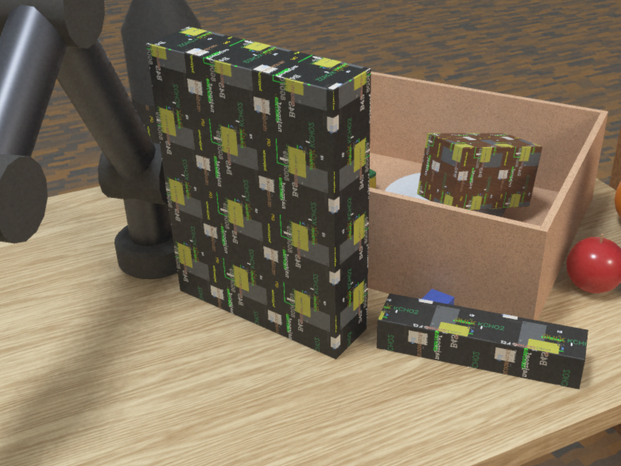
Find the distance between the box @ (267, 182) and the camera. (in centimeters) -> 72.9 centimetres
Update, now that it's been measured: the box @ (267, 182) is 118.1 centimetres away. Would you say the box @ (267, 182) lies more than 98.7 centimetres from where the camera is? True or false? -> true
